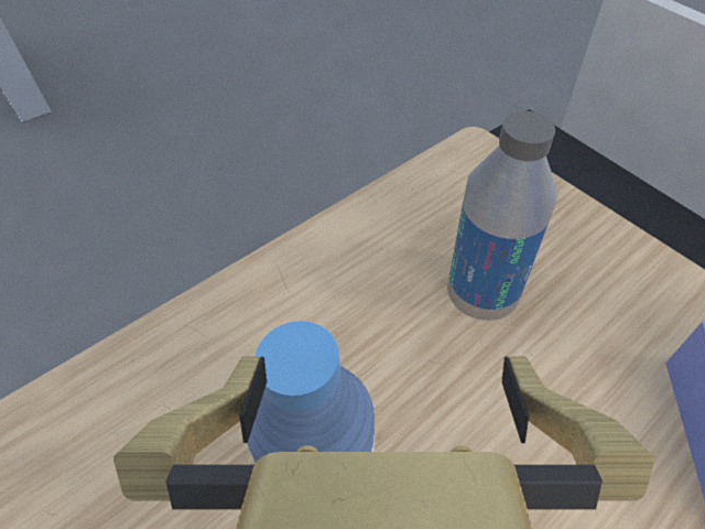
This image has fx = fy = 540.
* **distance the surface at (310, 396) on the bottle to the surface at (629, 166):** 23 in.
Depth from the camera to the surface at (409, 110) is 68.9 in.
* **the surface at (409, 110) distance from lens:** 68.9 in.
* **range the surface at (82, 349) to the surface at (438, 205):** 39.2 in.
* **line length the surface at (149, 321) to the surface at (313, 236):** 6.3 in.
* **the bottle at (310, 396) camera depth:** 8.1 in.
